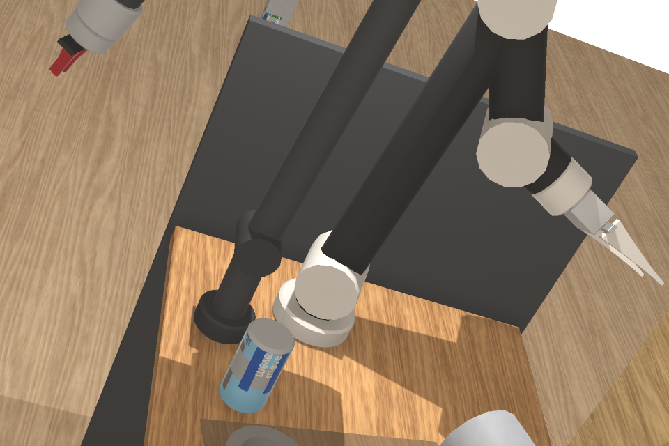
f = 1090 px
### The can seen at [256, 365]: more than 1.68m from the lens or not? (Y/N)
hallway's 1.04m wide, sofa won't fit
N

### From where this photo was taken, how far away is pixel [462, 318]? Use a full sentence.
Seen from the camera, pixel [462, 318] lies at a depth of 1.86m.

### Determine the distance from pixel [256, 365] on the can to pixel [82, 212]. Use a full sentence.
As the crow flies, pixel [256, 365] on the can to pixel [82, 212] is 1.79m.

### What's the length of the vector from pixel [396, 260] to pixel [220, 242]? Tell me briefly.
The straight-line distance between pixel [396, 260] and pixel [220, 242] is 0.29m.

